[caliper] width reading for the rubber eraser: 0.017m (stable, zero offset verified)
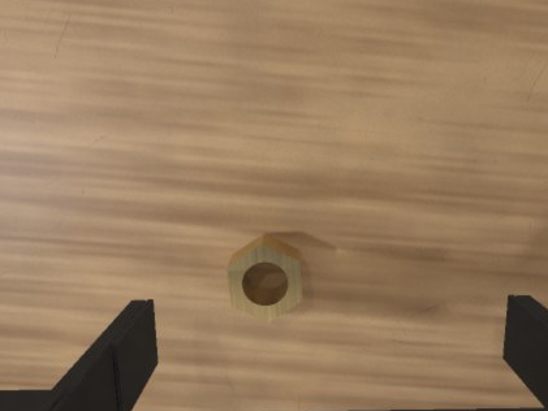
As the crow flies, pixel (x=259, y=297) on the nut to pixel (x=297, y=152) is 0.056m.
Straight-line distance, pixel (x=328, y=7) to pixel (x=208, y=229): 0.092m.
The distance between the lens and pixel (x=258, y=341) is 0.162m.
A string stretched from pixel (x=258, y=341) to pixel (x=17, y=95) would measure 0.128m.
